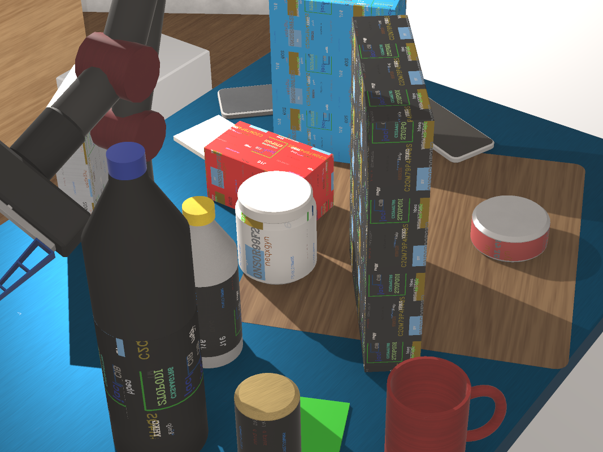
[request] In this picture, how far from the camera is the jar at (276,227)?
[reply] Relative to the camera, the jar at (276,227) sits at a depth of 120.8 cm.
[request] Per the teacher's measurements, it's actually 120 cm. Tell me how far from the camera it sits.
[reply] The distance from the camera to the jar at (276,227) is 120 cm.
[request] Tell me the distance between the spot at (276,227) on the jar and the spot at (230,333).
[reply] From the spot at (276,227) on the jar to the spot at (230,333) it is 12.8 cm.
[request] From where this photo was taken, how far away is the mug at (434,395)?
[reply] Relative to the camera, the mug at (434,395) sits at a depth of 104.7 cm.
